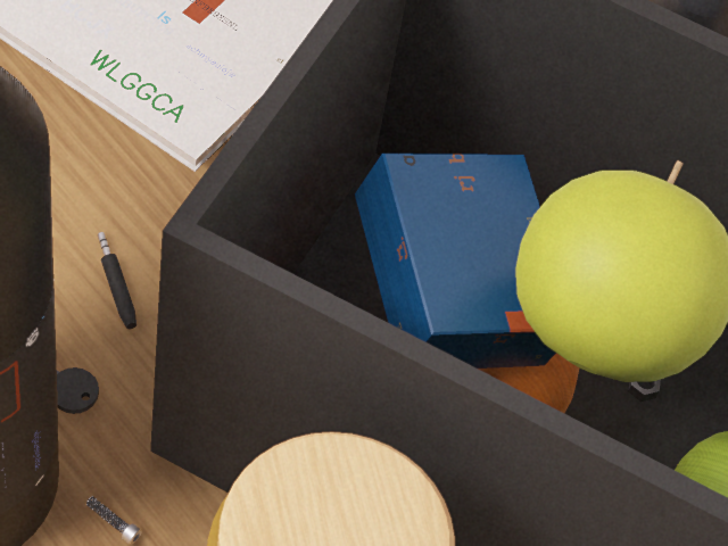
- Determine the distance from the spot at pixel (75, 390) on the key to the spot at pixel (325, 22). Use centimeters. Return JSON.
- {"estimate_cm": 20.5}
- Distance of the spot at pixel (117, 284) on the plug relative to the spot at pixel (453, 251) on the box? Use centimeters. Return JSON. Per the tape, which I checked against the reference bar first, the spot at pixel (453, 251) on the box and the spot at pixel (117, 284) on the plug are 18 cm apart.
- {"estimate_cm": 18}
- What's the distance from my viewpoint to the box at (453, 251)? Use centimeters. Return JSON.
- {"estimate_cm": 77.3}
